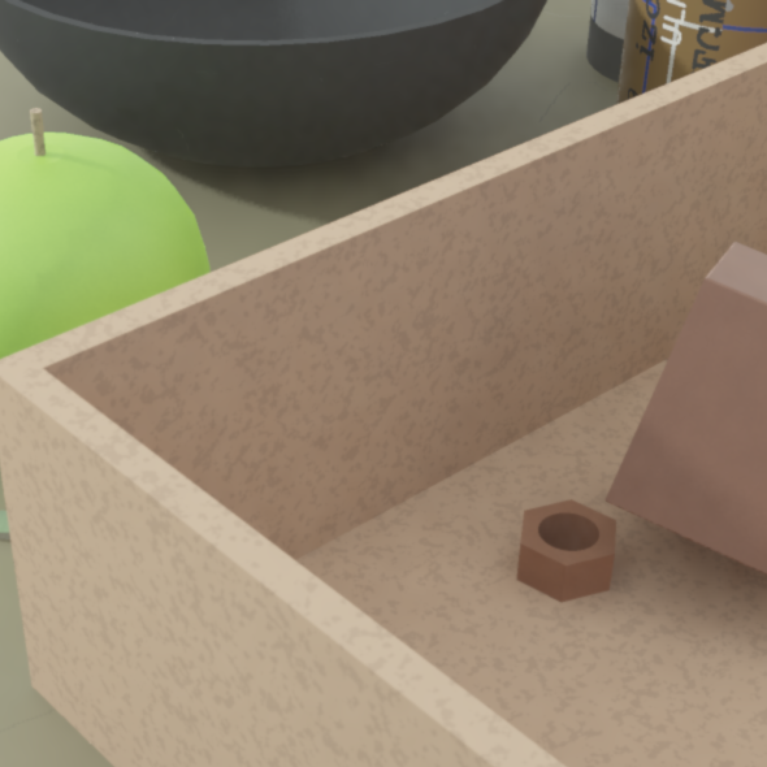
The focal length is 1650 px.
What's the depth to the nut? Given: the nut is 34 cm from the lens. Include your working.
Depth ≈ 34.0 cm (your figure)
So the depth is 34.0 cm.
